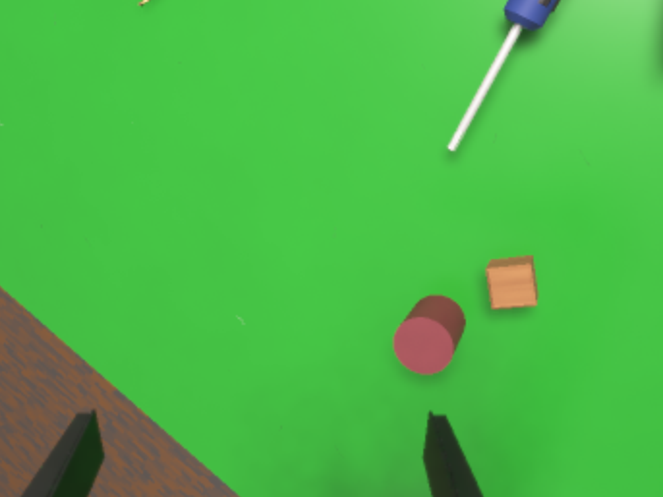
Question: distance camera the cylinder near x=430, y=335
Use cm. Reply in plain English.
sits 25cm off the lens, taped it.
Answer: 25cm from the camera.

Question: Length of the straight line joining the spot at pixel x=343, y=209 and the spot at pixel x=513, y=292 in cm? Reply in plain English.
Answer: I get 9cm.

